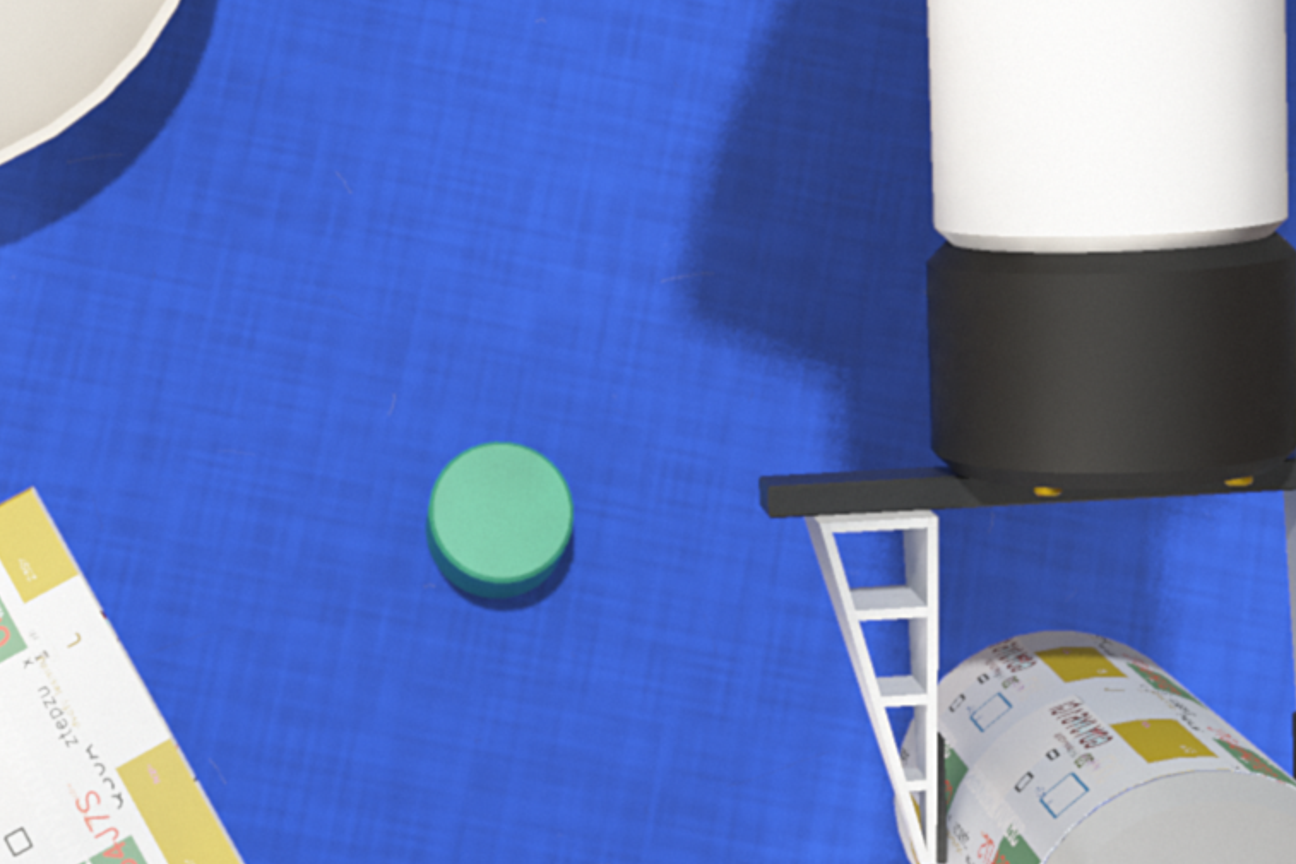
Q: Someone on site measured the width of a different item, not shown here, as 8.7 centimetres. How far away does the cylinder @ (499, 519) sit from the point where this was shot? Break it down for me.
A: Physical span ≈ 3.6 cm
Opposite edges: (432, 497), (565, 542)
Apparent span = √((565 − 432)² + (542 − 497)²) = 140 px
Focal length ≈ 2990 px
Distance = focal length × physical span / apparent span = 2990 × 3.6 / 140 = 76.9 cm
